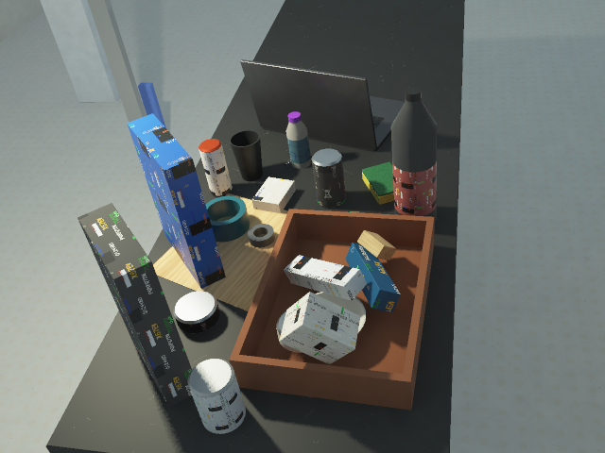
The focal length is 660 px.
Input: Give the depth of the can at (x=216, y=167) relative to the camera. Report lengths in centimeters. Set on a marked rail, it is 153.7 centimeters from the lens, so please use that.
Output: 153.7 centimeters
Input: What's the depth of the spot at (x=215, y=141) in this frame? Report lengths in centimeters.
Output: 153.3 centimeters
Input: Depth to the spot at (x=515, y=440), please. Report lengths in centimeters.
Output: 202.4 centimeters
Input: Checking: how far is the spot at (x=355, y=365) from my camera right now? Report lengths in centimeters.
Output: 115.7 centimeters
